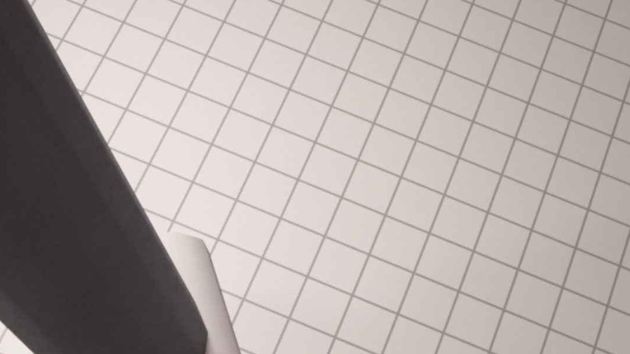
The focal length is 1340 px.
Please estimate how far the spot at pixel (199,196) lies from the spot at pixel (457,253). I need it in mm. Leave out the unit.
188

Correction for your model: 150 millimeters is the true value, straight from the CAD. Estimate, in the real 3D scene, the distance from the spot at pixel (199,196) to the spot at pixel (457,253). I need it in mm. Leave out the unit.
150

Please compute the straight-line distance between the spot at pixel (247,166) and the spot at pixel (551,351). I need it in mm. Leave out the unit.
201

